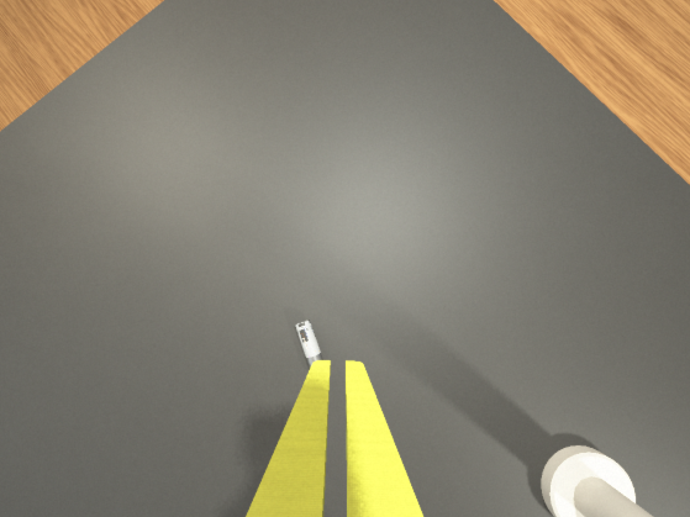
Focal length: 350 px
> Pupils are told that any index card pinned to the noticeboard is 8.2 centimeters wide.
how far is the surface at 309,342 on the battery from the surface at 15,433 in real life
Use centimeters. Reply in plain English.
They're about 37.5 centimeters apart.
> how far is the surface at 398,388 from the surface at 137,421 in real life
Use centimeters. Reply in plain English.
About 31.4 centimeters, straight-line.
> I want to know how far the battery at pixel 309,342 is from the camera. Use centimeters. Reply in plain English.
Around 40.7 centimeters.
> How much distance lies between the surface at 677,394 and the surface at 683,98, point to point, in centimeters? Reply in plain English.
Approximately 117.3 centimeters.
